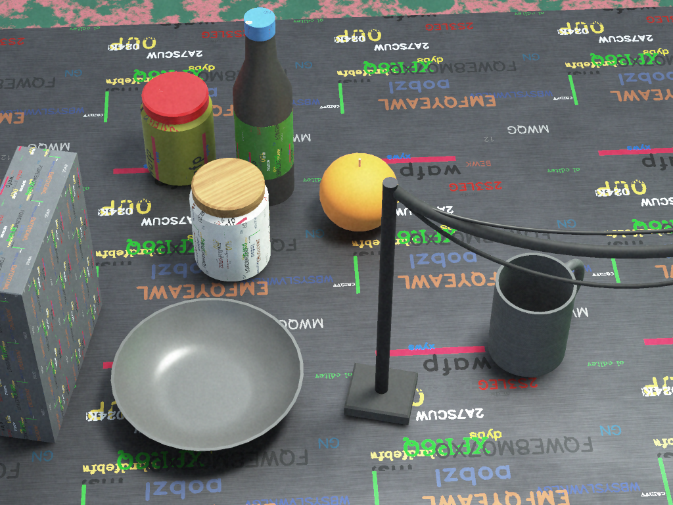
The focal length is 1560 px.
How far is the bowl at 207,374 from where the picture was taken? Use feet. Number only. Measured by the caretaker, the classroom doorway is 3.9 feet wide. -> 4.9
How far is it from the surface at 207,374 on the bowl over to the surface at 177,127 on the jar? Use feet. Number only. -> 0.9
